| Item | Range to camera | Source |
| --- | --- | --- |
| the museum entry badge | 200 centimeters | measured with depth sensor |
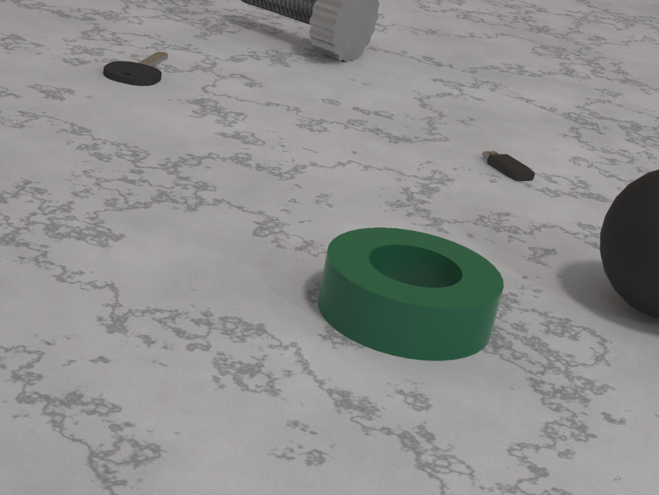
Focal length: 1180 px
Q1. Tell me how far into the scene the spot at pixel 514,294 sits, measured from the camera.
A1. Around 43.3 centimeters.

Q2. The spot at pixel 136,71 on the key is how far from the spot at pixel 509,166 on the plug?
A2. Around 19.2 centimeters.

